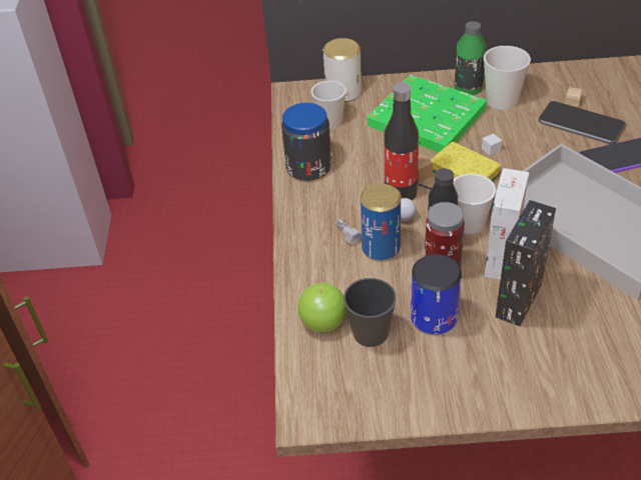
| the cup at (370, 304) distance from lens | 134 centimetres |
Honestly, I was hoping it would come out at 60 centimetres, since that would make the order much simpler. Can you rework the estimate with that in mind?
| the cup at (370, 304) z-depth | 134 centimetres |
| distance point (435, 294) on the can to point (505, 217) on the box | 17 centimetres |
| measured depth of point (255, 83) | 332 centimetres |
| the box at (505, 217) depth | 130 centimetres |
